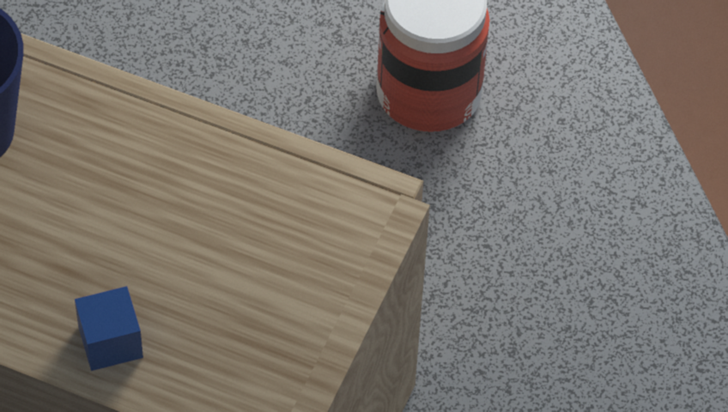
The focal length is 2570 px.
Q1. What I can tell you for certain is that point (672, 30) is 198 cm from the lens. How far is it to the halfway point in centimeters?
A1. Going by the figure you gave, it's 99 cm.

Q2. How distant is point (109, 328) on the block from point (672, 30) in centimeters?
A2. It comes to 105 cm.

